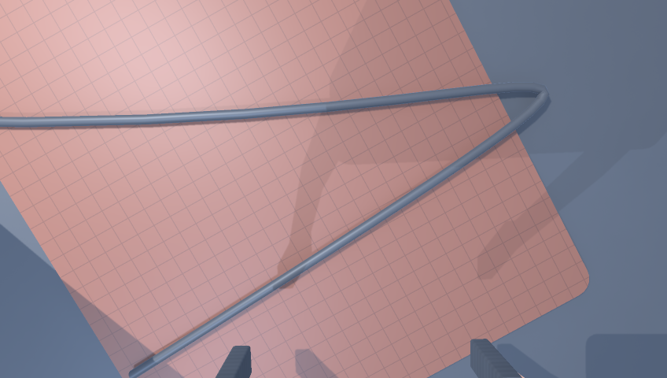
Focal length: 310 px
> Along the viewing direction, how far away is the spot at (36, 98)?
18.8cm.
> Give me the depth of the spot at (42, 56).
18.7cm.
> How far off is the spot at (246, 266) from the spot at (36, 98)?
16.1cm.
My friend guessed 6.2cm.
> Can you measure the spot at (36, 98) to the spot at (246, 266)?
16.1cm.
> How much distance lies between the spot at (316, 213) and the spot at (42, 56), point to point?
18.8cm.
